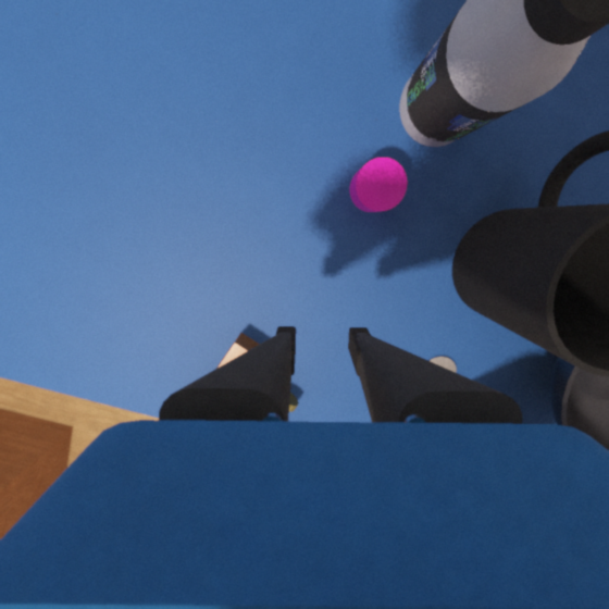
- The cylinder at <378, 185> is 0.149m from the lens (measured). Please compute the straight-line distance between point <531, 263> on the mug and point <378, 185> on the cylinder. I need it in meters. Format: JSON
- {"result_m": 0.068}
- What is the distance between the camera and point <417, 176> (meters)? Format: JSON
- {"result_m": 0.169}
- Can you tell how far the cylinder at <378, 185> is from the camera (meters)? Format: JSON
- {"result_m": 0.149}
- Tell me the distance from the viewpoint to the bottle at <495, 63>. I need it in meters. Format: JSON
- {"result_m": 0.094}
